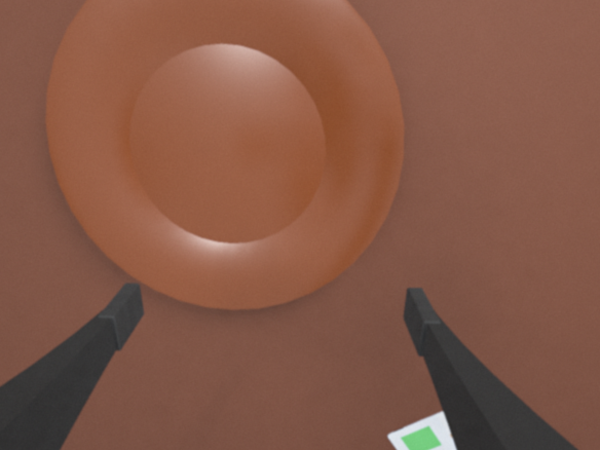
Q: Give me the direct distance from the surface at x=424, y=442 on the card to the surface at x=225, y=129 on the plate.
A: roughly 32.8 centimeters
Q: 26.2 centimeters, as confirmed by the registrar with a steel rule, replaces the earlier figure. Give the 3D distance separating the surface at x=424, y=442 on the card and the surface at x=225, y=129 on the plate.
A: 26.2 centimeters
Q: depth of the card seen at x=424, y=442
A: roughly 29.9 centimeters
